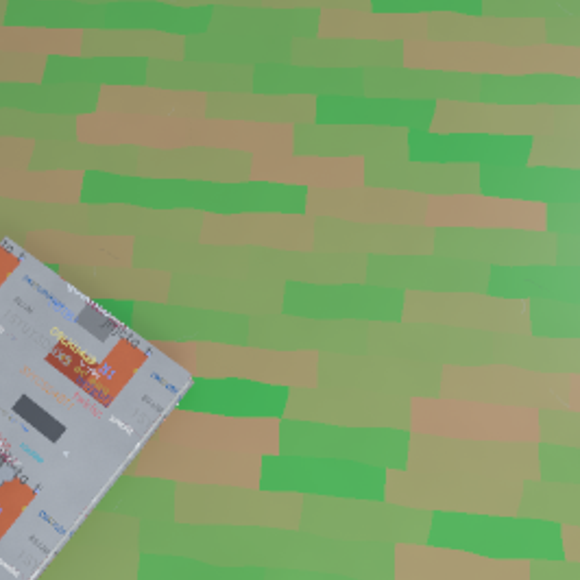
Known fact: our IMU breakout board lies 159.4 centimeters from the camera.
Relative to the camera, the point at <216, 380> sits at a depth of 35.5 centimeters.
